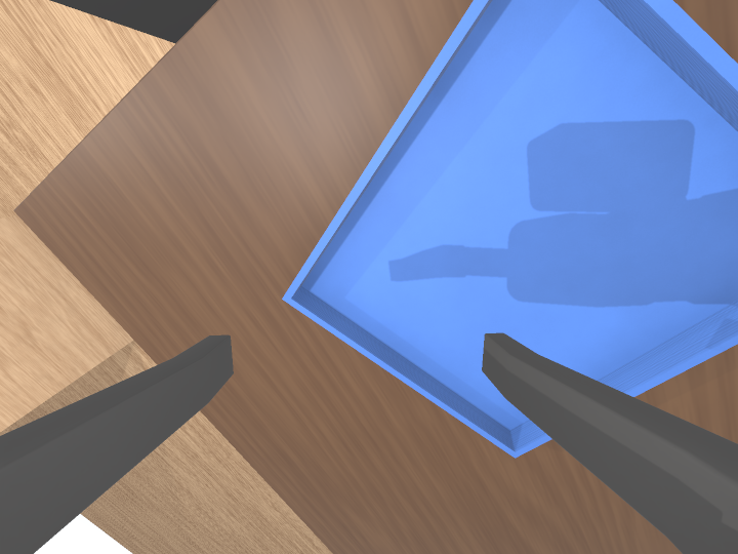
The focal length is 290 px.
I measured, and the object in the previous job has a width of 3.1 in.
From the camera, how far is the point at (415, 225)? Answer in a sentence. It's 8.4 in away.
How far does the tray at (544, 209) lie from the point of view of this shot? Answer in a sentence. The camera is 7.6 in from the tray at (544, 209).
